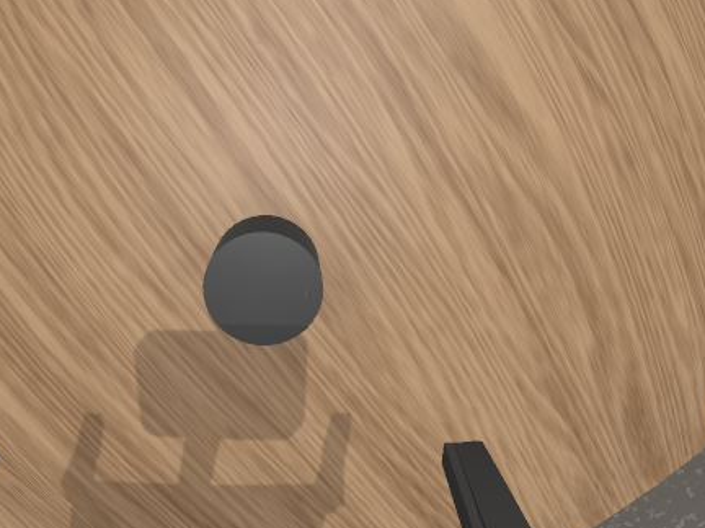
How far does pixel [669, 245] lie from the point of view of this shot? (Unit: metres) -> 0.233 m.
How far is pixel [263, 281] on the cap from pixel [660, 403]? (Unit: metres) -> 0.229 m.
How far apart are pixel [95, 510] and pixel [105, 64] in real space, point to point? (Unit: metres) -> 0.222 m.
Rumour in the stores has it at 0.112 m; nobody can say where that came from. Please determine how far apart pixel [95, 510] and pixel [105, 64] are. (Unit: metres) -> 0.222 m.
